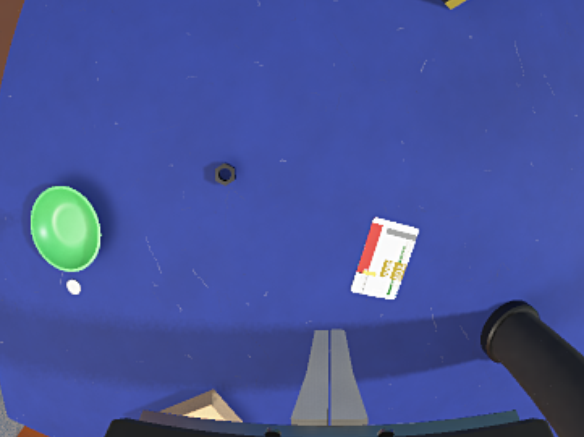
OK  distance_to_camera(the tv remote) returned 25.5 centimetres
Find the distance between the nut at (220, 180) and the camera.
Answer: ~35.1 centimetres
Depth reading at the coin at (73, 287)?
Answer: ~37.7 centimetres
